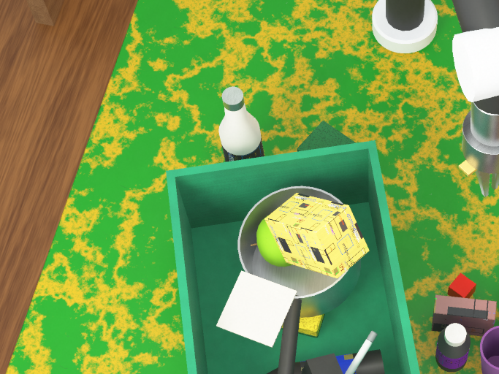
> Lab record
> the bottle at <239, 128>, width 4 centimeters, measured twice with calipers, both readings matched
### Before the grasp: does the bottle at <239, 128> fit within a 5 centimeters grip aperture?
yes

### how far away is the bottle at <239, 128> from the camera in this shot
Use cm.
126 centimeters

